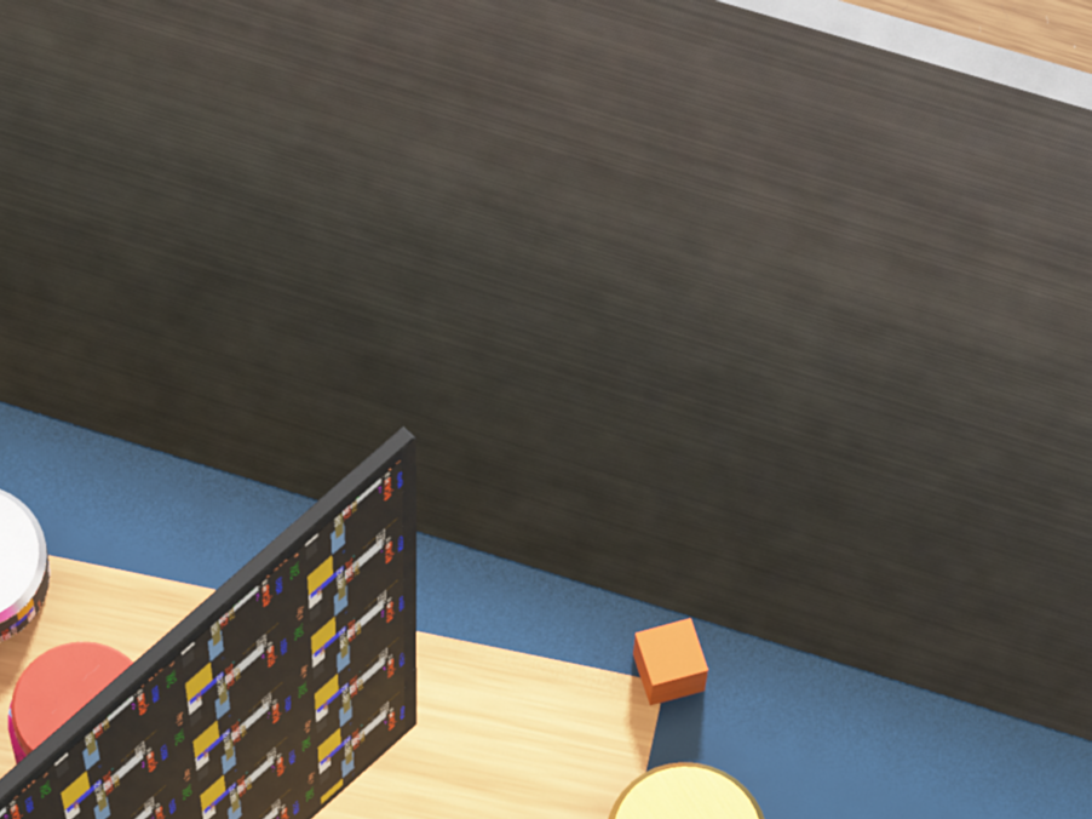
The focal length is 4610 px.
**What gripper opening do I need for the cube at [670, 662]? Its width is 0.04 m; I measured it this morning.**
0.04 m.

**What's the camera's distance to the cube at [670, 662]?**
Roughly 2.75 m.

